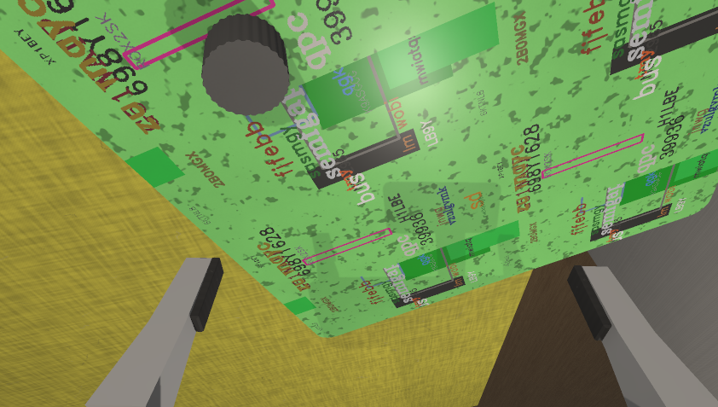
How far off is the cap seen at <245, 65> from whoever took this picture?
17.1 cm.
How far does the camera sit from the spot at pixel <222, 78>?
17.3 cm.
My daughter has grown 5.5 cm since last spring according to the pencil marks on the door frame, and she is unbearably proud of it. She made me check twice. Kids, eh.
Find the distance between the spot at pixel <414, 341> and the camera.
45.7 cm.
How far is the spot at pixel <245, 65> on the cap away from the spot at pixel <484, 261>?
26.2 cm.
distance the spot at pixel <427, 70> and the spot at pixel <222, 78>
9.9 cm.
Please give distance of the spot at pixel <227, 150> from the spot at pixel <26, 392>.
33.6 cm.
